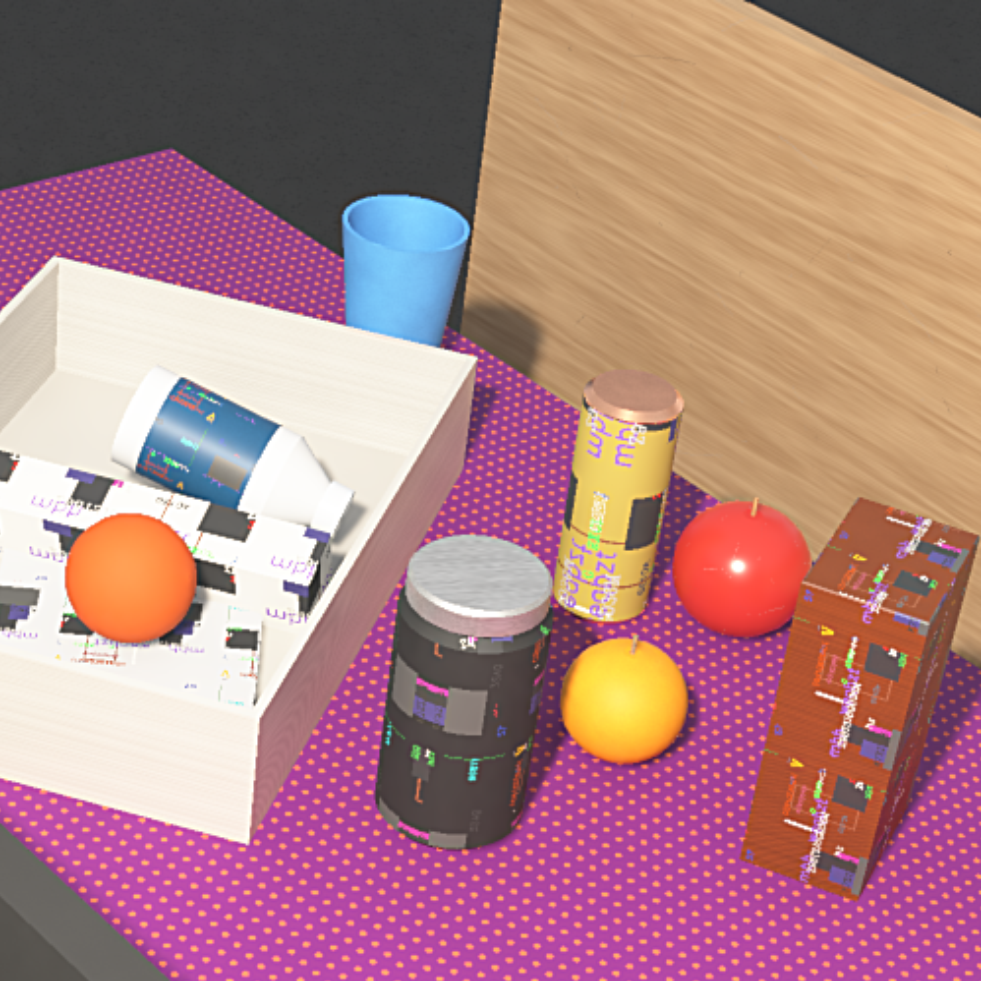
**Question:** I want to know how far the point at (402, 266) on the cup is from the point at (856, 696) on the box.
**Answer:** about 0.48 m

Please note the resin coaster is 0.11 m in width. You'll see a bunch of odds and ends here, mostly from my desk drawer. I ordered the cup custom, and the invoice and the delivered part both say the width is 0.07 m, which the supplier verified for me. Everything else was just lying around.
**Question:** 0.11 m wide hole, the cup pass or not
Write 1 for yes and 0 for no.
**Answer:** 1

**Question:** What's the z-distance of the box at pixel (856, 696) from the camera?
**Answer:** about 1.27 m

